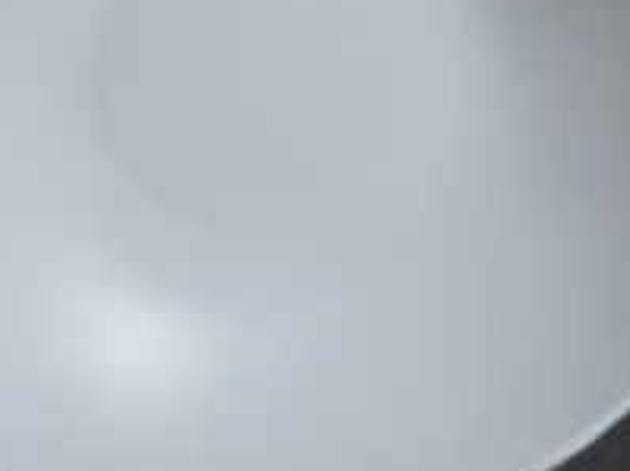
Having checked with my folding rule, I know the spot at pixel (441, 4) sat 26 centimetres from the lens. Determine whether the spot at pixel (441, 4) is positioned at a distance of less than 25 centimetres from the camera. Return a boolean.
false
